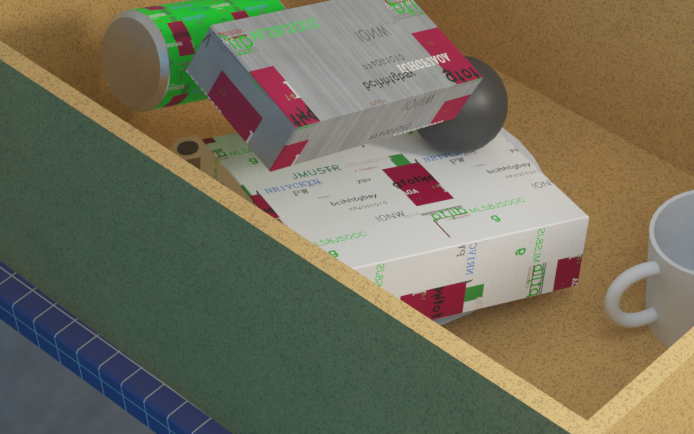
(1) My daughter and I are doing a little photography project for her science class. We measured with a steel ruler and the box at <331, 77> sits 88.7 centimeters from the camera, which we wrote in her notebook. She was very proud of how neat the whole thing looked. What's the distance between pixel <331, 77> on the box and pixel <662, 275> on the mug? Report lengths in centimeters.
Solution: ~18.5 centimeters
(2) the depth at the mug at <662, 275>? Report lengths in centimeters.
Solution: ~93.9 centimeters
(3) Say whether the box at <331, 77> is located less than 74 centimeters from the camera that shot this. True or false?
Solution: False
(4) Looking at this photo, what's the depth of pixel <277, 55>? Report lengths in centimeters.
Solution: ~88 centimeters
